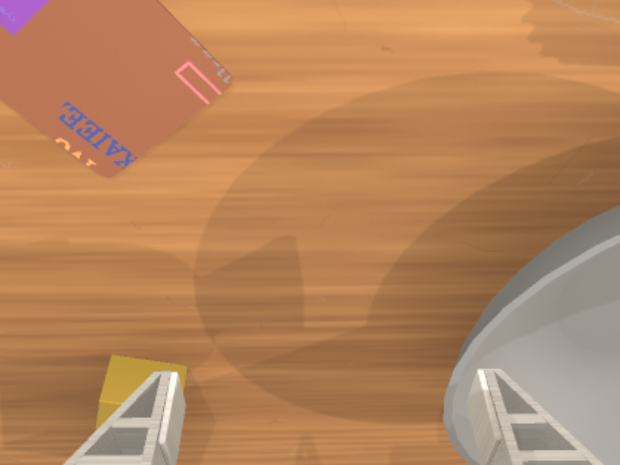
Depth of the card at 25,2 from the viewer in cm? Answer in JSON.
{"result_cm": 14.4}
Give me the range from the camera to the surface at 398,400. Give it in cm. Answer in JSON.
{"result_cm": 27.4}
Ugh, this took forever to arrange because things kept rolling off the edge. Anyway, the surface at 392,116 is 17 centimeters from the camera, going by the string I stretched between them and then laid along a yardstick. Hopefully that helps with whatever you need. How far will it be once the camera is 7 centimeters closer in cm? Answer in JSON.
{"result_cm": 10}
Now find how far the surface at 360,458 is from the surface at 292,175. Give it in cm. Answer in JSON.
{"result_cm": 18.8}
